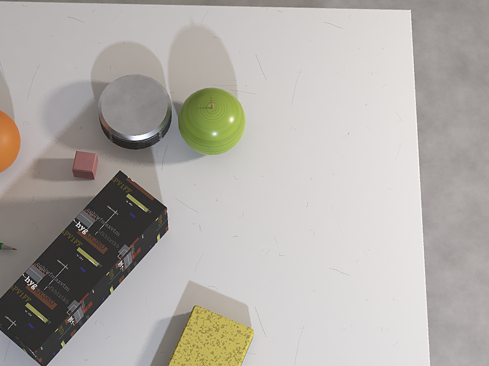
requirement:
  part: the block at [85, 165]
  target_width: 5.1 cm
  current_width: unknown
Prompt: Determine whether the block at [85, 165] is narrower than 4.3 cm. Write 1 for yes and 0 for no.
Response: 1

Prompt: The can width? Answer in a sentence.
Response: It measures about 8.4 cm.

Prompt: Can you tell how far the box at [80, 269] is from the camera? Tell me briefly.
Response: Roughly 117 cm from the viewpoint.

